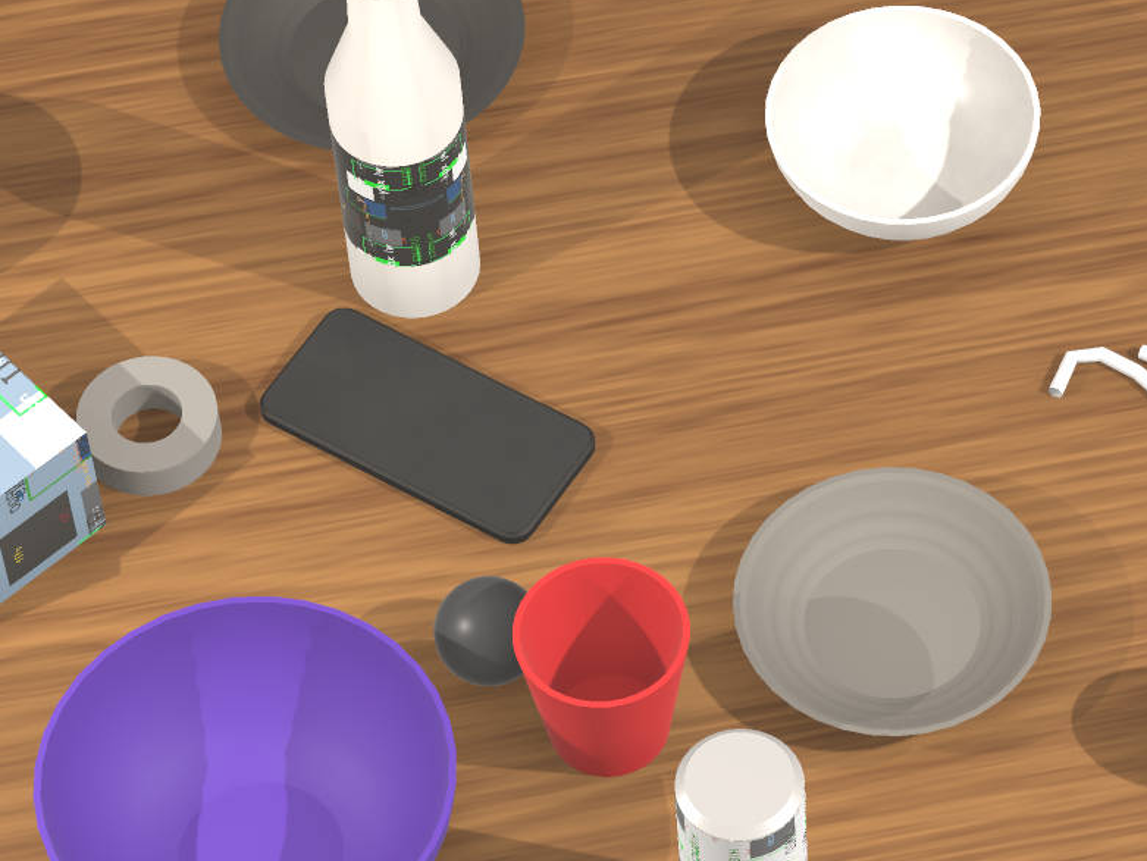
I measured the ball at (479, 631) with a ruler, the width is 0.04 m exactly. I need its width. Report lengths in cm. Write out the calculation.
True size = 4.0 cm (given)
Answer: 4.0 cm
